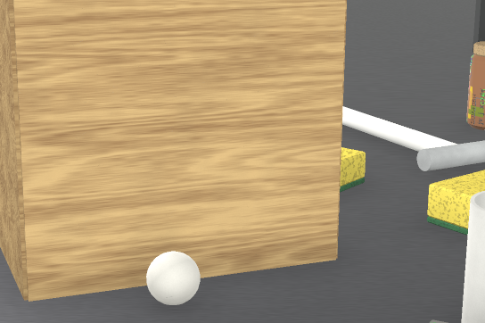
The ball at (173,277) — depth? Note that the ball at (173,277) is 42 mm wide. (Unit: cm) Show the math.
True size ≈ 4.2 cm (given)
Endpoints: (146, 278), (200, 278)
Apparent size = 200 − 146 = 54 px
Focal length ≈ 1000 px
Depth = focal length × true size ÷ apparent size = 1000 × 4.2 ÷ 54 = 77.8 cm
